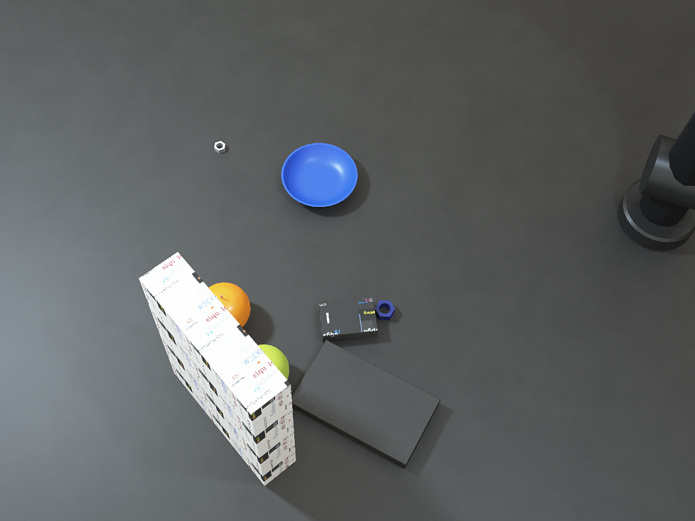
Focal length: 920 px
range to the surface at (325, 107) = 151.4 centimetres
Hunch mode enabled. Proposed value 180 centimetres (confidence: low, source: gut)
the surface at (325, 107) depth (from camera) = 151.4 centimetres
